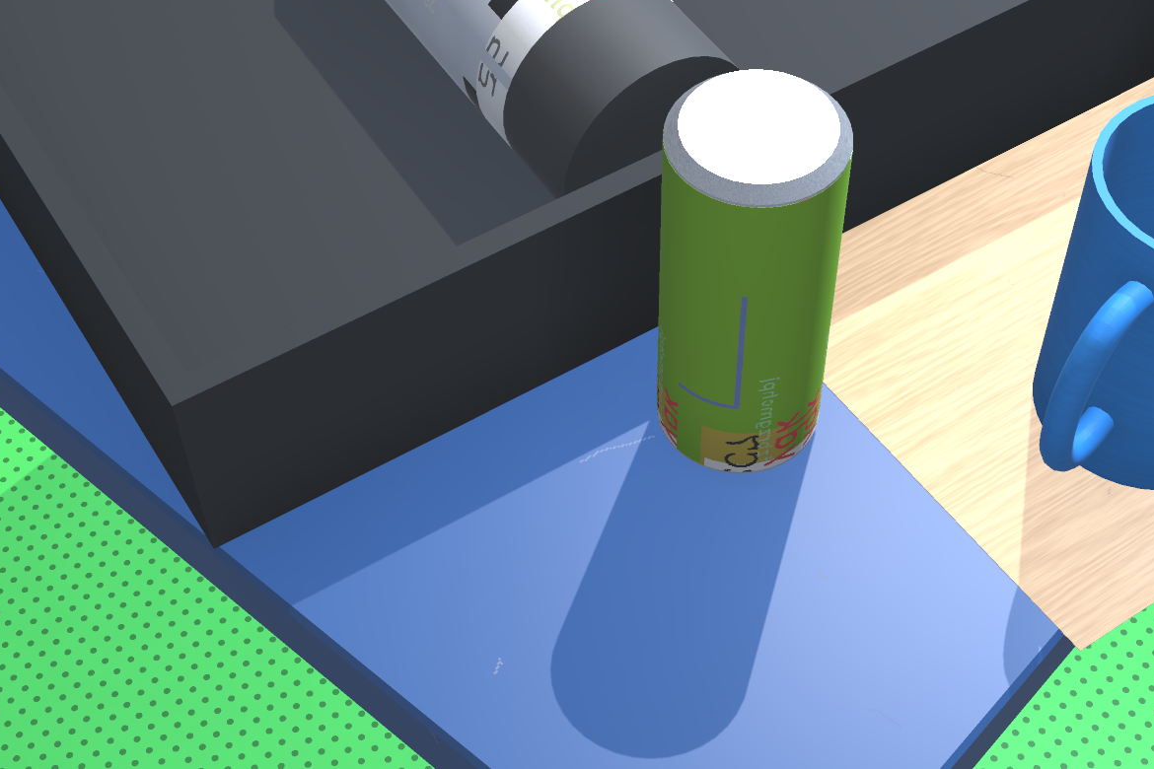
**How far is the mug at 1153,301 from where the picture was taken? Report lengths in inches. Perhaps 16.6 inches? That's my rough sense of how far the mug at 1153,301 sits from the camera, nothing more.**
22.5 inches

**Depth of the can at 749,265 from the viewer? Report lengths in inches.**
22 inches

